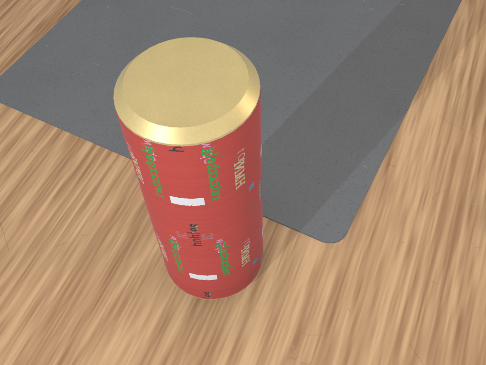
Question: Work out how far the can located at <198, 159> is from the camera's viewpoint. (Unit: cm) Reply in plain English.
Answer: Relative to the camera, the can located at <198, 159> sits at a depth of 19.7 cm.

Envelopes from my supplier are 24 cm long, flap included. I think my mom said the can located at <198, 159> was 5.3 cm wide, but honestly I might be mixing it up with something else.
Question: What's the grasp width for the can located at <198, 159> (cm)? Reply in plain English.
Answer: The width of the can located at <198, 159> is 5.1 cm.

